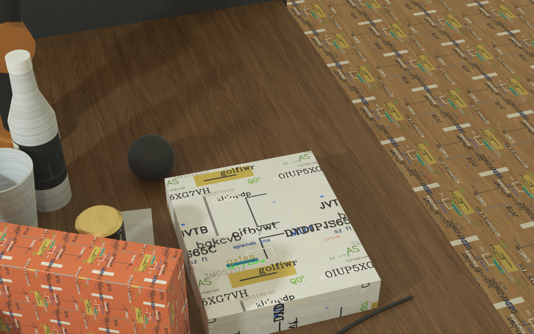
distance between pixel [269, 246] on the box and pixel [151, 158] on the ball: 232mm
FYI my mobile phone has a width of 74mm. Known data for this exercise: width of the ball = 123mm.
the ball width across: 123mm
